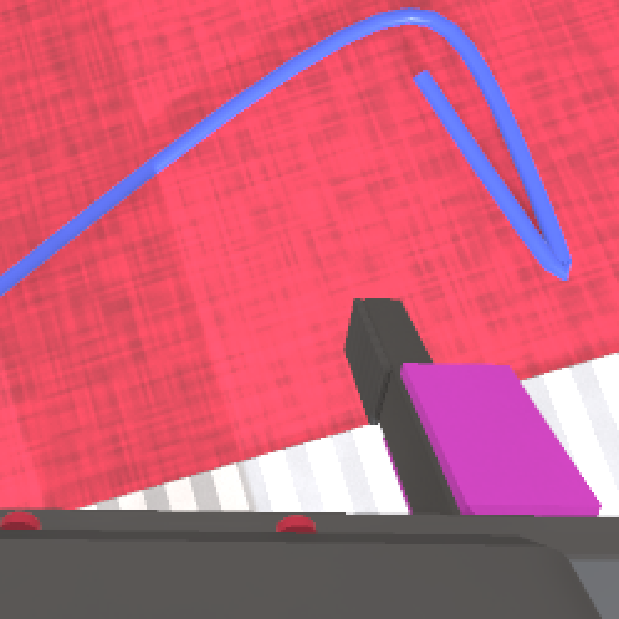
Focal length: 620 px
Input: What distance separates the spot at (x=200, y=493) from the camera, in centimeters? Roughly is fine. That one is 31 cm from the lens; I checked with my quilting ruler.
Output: 31
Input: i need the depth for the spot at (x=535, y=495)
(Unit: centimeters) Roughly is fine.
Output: 13
